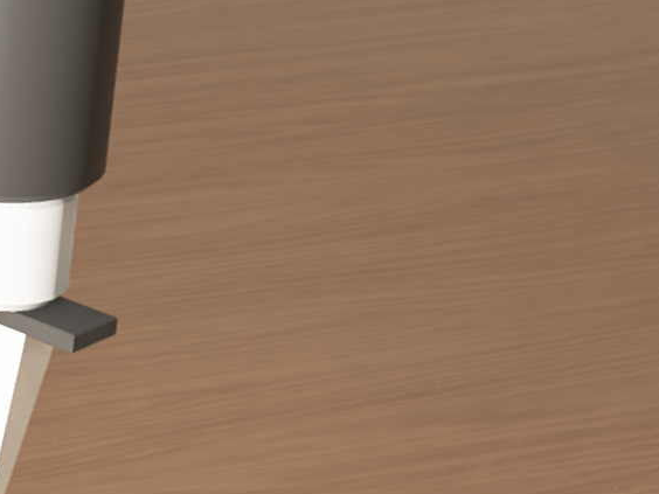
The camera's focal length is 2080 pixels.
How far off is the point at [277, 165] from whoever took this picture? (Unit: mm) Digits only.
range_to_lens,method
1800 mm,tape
1800
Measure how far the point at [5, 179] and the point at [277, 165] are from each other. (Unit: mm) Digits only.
1118
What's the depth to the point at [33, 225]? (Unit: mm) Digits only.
705
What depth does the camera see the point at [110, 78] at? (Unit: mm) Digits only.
705
